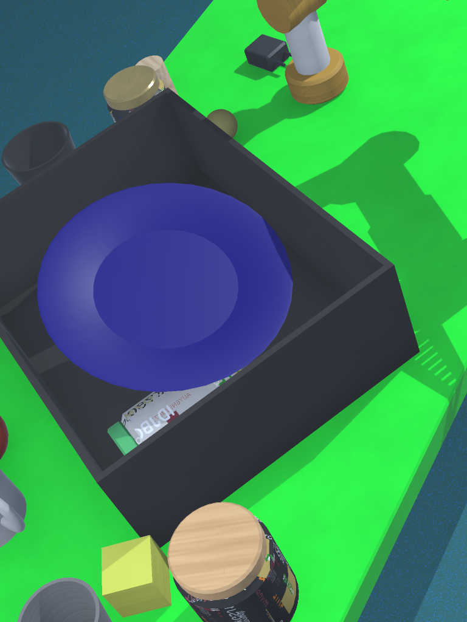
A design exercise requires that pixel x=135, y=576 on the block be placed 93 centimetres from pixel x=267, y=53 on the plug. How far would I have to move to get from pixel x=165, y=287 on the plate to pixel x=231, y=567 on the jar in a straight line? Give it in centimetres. 29.5 centimetres
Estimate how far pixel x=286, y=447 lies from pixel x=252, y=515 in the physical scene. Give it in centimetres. 14.8 centimetres
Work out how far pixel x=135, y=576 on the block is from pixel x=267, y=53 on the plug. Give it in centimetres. 71.1 centimetres
